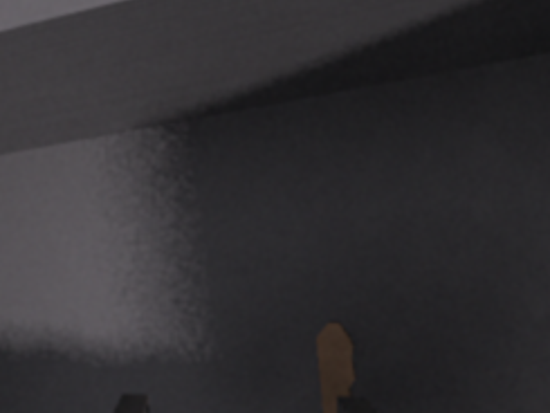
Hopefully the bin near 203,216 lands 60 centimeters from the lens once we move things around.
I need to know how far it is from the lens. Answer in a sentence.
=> The camera is separated from the bin near 203,216 by 16.5 centimeters.
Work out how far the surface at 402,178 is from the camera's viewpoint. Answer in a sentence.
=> The range from the camera to the surface at 402,178 is 15.5 centimeters.
